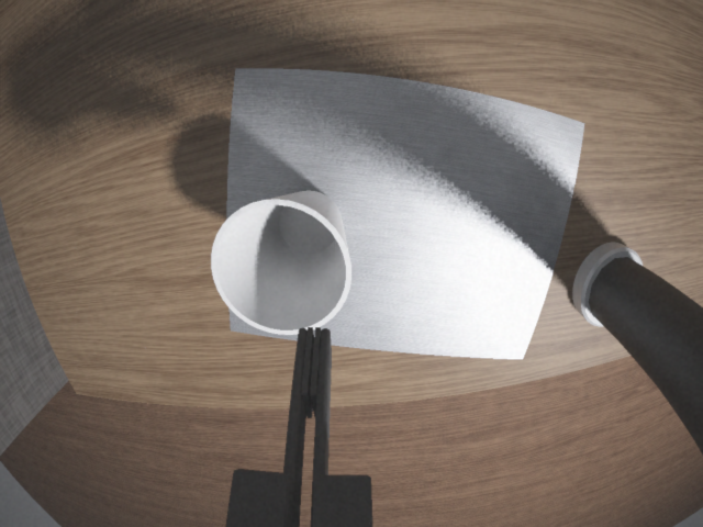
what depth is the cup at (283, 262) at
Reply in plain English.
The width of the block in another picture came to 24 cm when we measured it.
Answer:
Looks like 27.2 cm.
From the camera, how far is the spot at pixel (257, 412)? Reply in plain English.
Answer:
124.7 cm from the camera.
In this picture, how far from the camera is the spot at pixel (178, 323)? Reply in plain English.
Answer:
Roughly 33.7 cm from the viewpoint.
